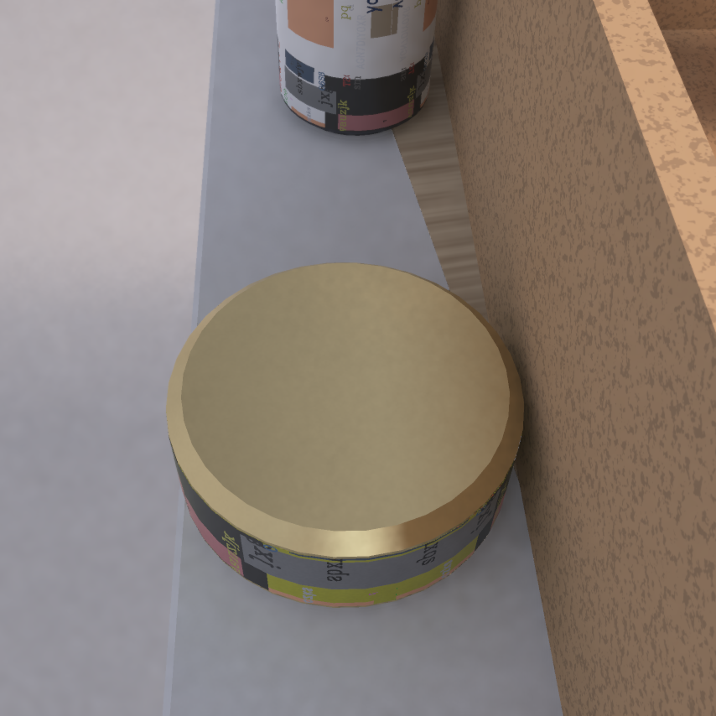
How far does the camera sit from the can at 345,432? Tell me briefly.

Estimated at 0.218m.

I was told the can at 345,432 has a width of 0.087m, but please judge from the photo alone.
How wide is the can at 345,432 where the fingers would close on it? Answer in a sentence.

I'd estimate 0.081m.

